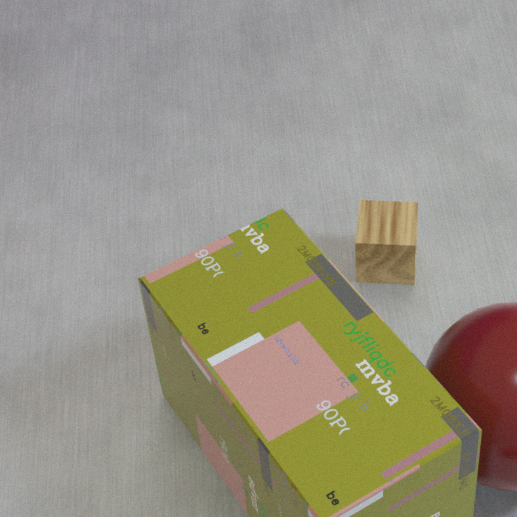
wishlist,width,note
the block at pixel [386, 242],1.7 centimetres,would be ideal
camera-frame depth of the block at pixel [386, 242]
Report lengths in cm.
55.2

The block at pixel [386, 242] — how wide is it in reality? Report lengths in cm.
2.6

